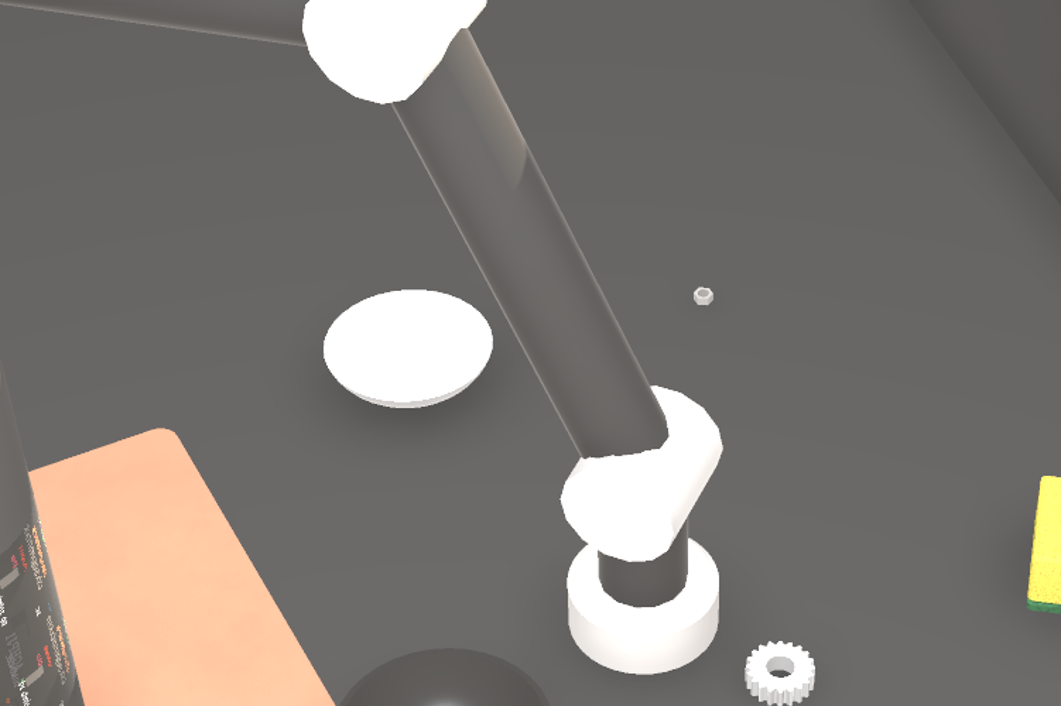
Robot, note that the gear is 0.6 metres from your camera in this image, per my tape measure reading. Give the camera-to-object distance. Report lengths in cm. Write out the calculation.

Distance from the camera ≈ 60.0 cm (your figure)
So the depth is 60.0 cm.
